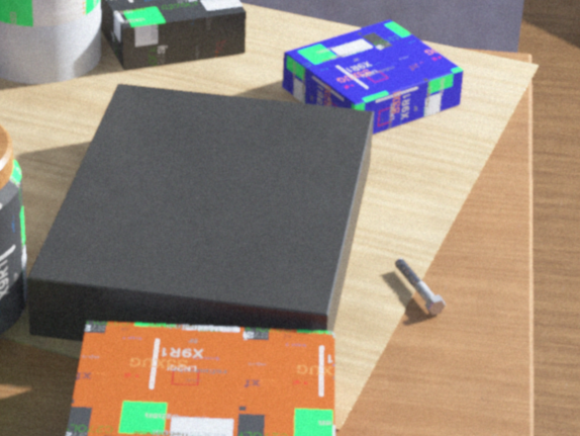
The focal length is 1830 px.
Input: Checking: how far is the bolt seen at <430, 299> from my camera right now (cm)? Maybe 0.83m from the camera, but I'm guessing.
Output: 94.5 cm.
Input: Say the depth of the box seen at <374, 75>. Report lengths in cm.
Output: 110.2 cm.
